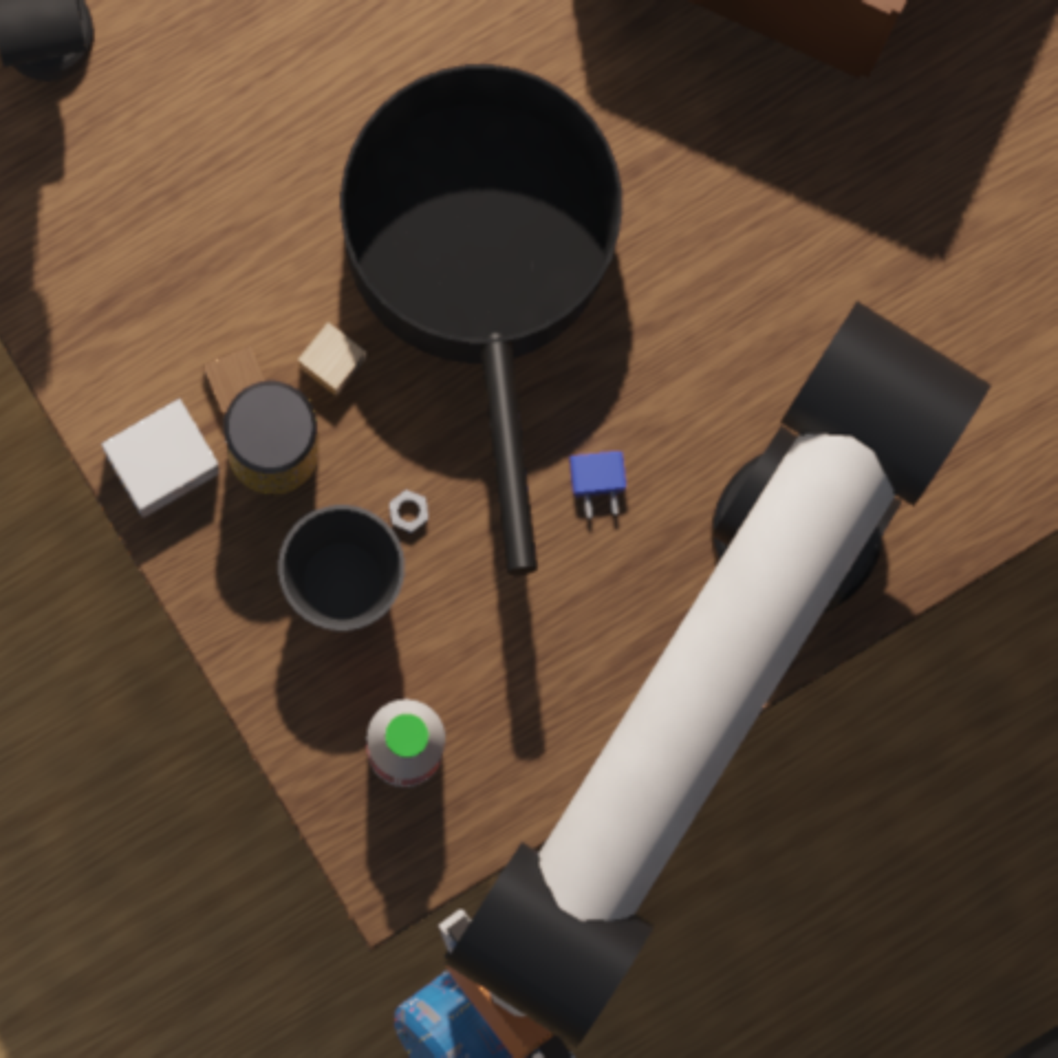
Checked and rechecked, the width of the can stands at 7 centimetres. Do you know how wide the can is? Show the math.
Physical size ≈ 7.0 cm (as stated)
Answer: 7.0 cm
